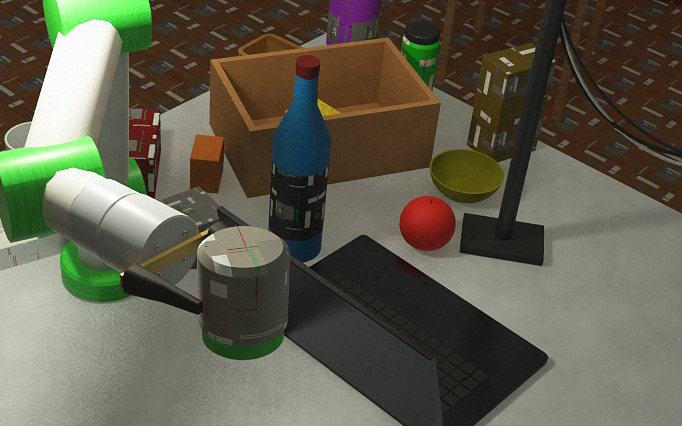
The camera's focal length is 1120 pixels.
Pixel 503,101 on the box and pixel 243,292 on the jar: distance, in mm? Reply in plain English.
The vector from pixel 503,101 on the box to pixel 243,292 on the jar has a length of 870 mm.
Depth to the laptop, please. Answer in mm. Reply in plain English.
The depth of the laptop is 1216 mm.
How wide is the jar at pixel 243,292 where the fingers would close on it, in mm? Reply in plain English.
The width across the jar at pixel 243,292 works out to 77 mm.
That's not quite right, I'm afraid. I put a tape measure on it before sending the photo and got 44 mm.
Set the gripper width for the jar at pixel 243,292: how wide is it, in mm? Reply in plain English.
The width across the jar at pixel 243,292 works out to 44 mm.
